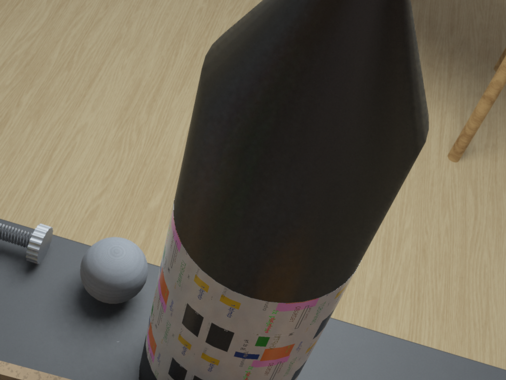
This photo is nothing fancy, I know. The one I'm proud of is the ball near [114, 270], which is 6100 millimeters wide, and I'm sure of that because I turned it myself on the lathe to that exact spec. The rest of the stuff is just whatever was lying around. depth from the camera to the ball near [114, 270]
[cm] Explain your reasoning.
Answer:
6100 millimeters can't be right, so I'll go by the picture.
Physical size ≈ 3.9 cm
Opposite edges: (80, 270), (147, 270)
Size in the image = 147 − 80 = 67 px
Focal length ≈ 780 px
Depth = focal length × physical size ÷ size in the image = 780 × 3.9 ÷ 67 = 45.4 cm
